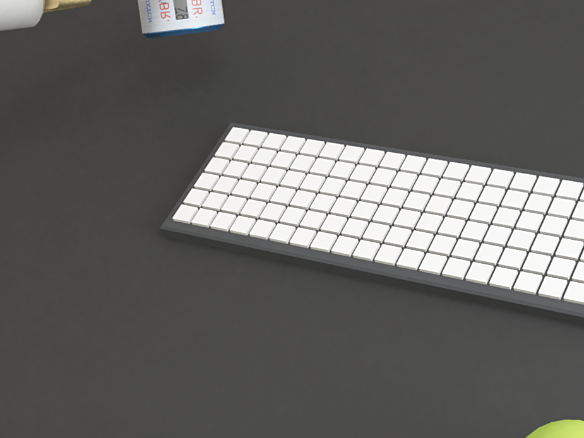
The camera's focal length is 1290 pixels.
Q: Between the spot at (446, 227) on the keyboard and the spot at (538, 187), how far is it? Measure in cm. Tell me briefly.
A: Somewhere around 7.9 cm.
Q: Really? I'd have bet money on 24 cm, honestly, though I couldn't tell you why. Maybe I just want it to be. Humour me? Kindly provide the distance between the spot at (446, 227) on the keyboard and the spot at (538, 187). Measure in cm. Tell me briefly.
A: That's roughly 7.9 cm.
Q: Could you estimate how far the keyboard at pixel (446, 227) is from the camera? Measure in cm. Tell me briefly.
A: Roughly 100 cm from the viewpoint.
